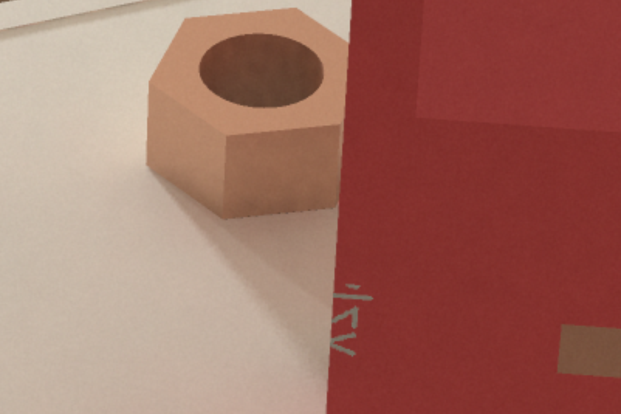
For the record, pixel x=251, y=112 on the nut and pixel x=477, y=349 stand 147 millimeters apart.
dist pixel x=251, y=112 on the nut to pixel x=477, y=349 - 147 millimeters
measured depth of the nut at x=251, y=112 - 1132 millimeters
